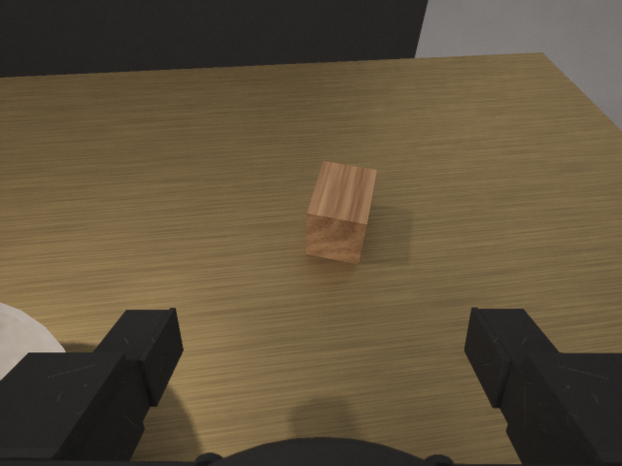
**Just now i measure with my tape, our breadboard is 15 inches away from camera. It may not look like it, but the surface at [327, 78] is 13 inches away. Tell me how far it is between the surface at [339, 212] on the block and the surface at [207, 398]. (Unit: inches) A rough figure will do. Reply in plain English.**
I get 4 inches.

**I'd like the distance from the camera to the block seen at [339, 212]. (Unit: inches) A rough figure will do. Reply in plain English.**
7 inches.

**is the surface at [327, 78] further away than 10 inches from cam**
yes

